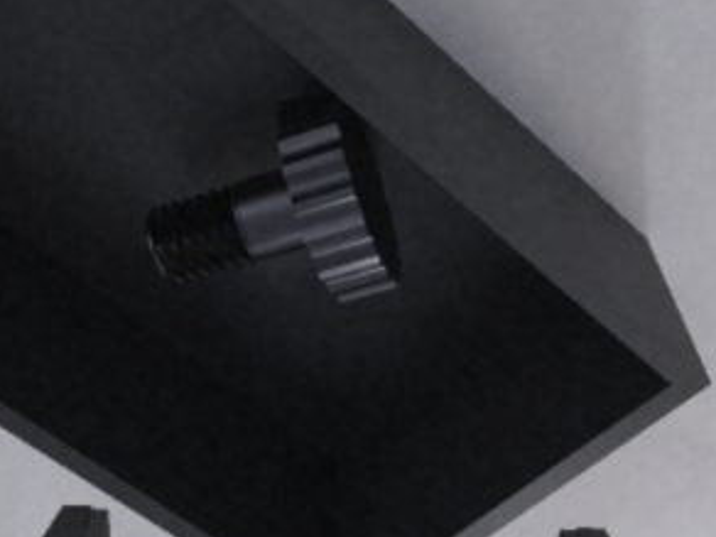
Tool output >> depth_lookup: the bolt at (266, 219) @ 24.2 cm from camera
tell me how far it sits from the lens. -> No need to estimate: it's 24.2 cm.
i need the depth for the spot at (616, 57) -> The camera is 26 cm from the spot at (616, 57).
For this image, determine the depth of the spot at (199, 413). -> The camera is 29.2 cm from the spot at (199, 413).
